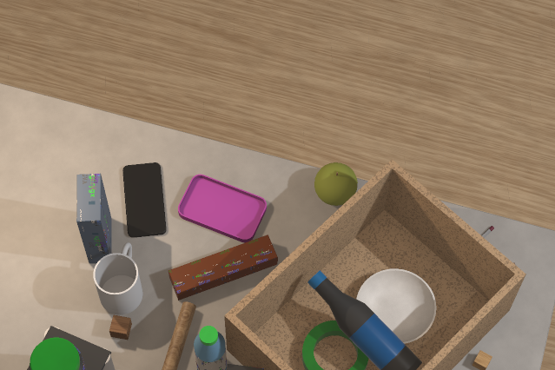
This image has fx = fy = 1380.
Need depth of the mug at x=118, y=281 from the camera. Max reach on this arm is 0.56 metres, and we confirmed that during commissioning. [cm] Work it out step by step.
Physical size ~ 11.0 cm
Opposite edges: (110, 254), (126, 313)
Size in the image = sqrt((126 - 110)**2 + (313 - 254)**2) = 61 px
Distance from the camera = focal length * physical size / size in the image = 1380 * 11.0 / 61 = 248.9 cm
